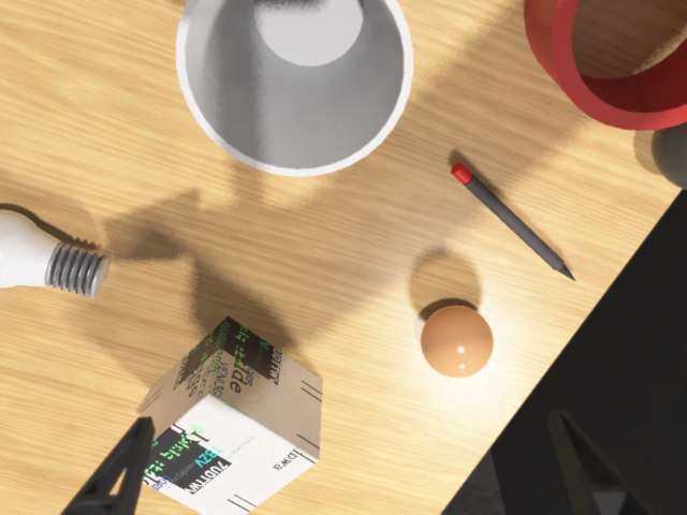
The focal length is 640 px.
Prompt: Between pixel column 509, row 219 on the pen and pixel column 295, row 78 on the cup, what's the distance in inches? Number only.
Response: 5.5

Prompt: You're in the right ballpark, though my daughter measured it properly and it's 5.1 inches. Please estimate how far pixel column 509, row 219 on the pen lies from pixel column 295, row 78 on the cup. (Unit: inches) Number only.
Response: 5.1

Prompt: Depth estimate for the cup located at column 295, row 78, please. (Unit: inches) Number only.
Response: 10.9

